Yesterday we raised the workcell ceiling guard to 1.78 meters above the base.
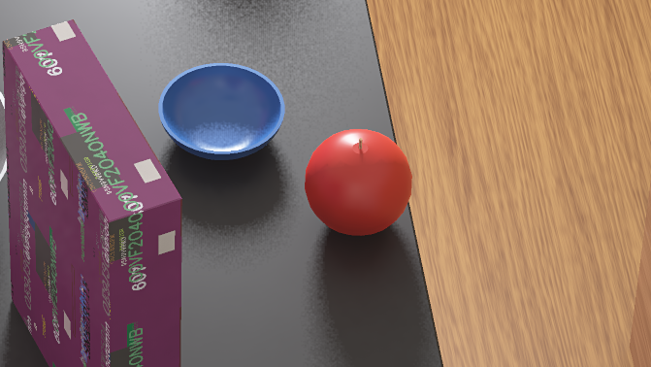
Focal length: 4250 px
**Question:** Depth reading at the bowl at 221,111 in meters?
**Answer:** Its depth is about 3.42 meters.

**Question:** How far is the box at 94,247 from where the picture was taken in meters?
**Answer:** I'd say 3.01 meters.

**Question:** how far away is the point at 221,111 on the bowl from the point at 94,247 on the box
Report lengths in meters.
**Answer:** The distance is about 0.43 meters.

